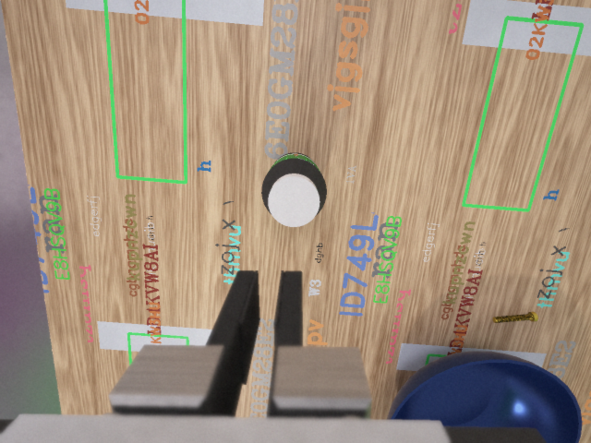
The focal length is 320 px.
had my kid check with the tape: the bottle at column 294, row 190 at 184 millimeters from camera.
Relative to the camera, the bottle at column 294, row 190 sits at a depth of 184 millimeters.
